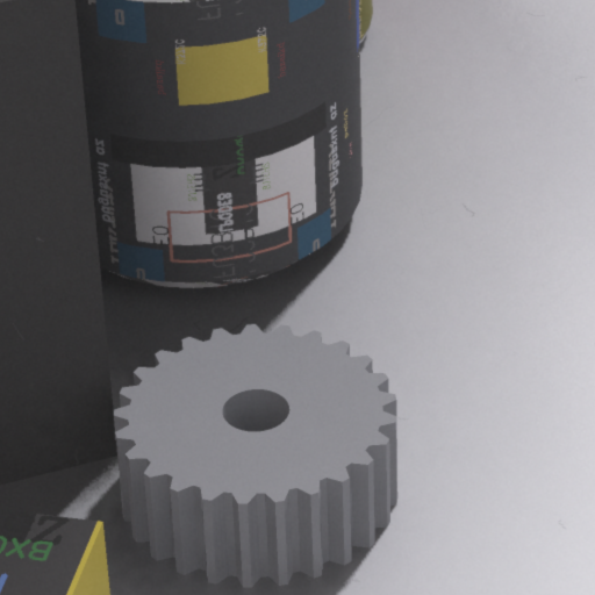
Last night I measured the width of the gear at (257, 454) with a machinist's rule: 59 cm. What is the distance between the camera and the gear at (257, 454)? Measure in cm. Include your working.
59 cm can't be right, so I'll go by the picture.
Physical span ~ 5.9 cm
Opposite edges: (117, 455), (396, 455)
Span in the image = 396 - 117 = 279 px
Focal length ~ 2730 px
Distance from the camera = focal length * physical span / span in the image = 2730 * 5.9 / 279 = 57.7 cm
